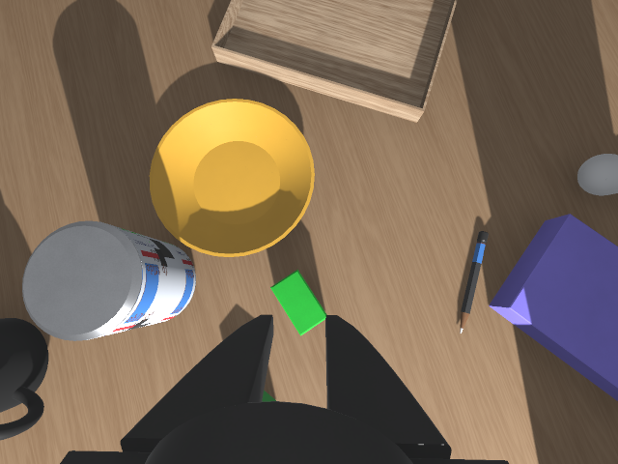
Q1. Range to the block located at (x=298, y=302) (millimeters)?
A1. The z-distance from the camera to the block located at (x=298, y=302) is 272mm.

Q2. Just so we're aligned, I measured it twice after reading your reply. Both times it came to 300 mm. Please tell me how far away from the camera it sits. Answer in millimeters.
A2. The z-distance from the camera to the block located at (x=298, y=302) is 300mm.

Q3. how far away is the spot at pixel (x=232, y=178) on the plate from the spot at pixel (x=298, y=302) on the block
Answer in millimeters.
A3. In the real scene, the spot at pixel (x=298, y=302) on the block and the spot at pixel (x=232, y=178) on the plate are separated by 153mm, point to point.

